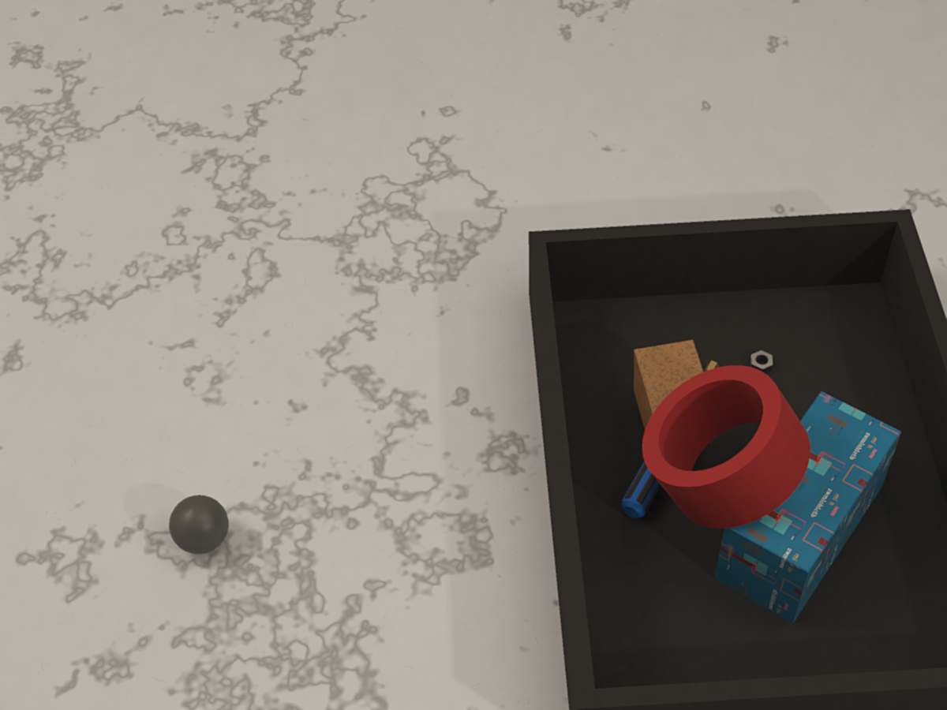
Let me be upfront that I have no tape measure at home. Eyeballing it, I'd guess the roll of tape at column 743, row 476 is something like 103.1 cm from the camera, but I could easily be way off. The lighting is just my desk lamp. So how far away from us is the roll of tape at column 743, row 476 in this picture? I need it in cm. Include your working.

Physical span ≈ 9.7 cm
Opposite edges: (664, 488), (789, 405)
Span in pixels = √((789 − 664)² + (488 − 405)²) = 150 px
Focal length ≈ 1420 px
Distance from the camera = focal length × physical span / span in pixels = 1420 × 9.7 / 150 = 91.8 cm
